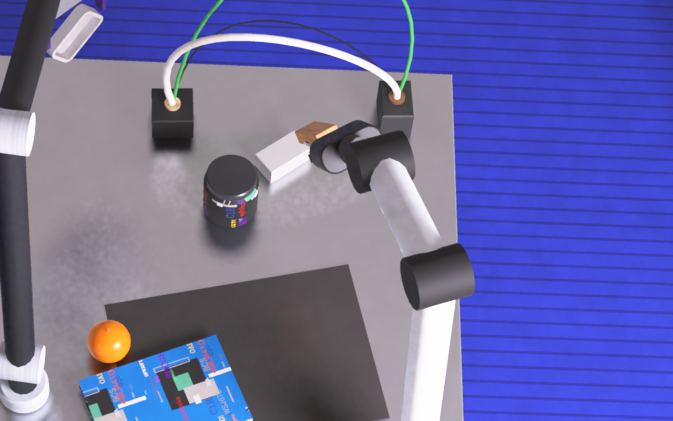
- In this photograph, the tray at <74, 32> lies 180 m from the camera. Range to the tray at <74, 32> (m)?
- It looks closer to 3.33 m, so I'd double-check that 180 m.
